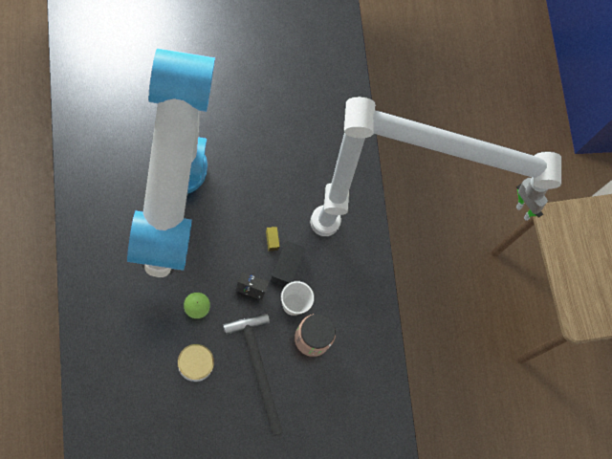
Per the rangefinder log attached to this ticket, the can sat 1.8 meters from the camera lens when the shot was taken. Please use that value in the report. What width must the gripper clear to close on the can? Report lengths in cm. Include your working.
Distance from the camera ≈ 180.0 cm (as stated)
Endpoints: (178, 362), (213, 362)
Size in the image = 213 - 178 = 35 px
Focal length ≈ 1030 px
Real size = distance from the camera * size in the image / focal length = 180.0 * 35 / 1030 = 6.1 cm
